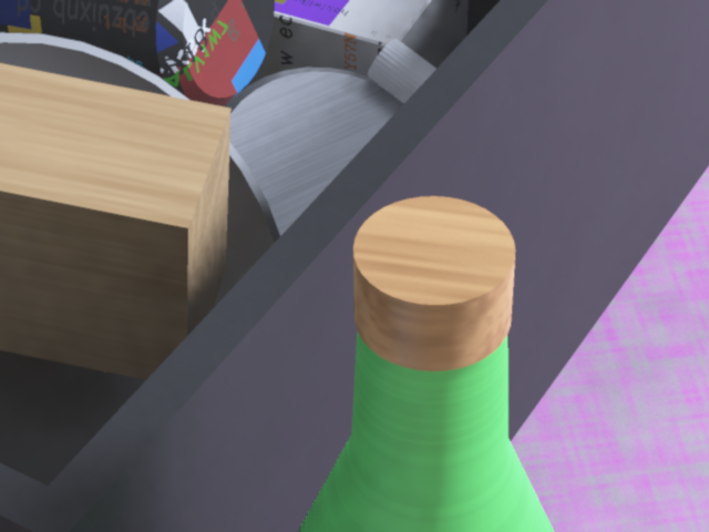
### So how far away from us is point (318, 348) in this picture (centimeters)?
Looks like 47.4 cm.

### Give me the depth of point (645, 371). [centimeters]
The depth is 66.7 cm.

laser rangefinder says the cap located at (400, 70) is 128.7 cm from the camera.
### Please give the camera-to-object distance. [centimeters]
The camera is 128.7 cm from the cap located at (400, 70).

